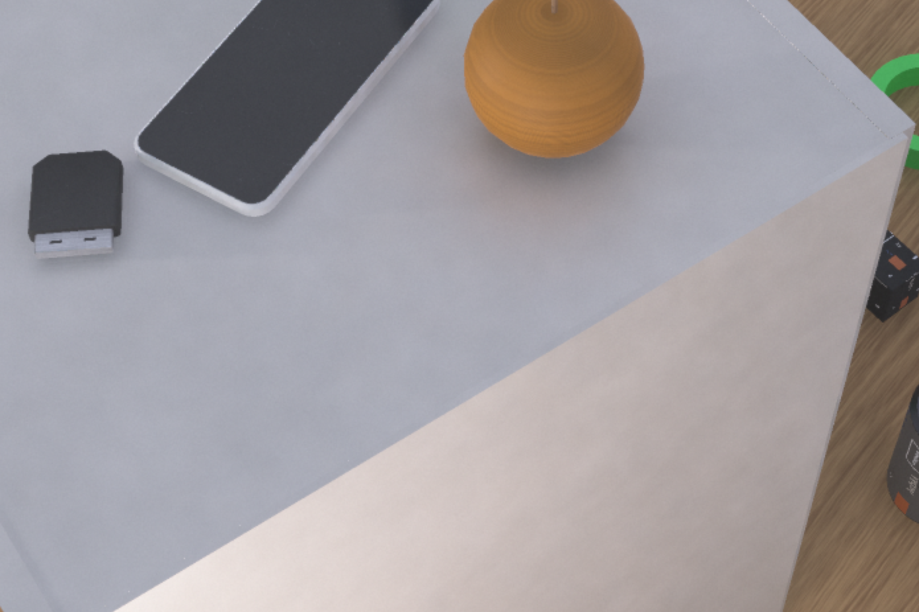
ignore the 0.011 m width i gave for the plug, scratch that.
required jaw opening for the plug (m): 0.038
